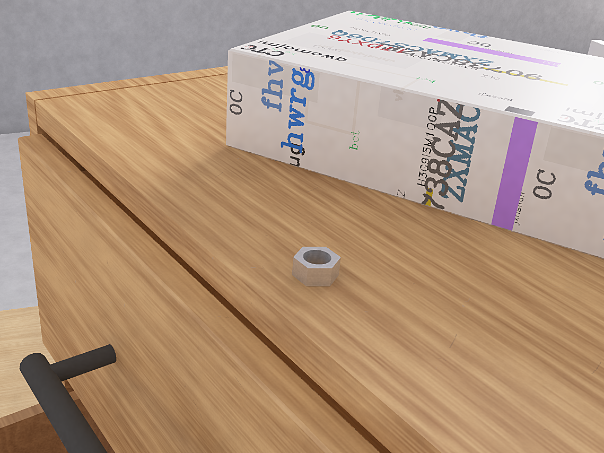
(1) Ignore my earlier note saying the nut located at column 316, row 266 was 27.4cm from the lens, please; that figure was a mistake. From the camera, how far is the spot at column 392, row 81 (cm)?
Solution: 26.7
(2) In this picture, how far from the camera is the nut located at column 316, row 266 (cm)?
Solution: 21.7
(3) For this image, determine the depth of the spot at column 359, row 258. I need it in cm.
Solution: 23.7
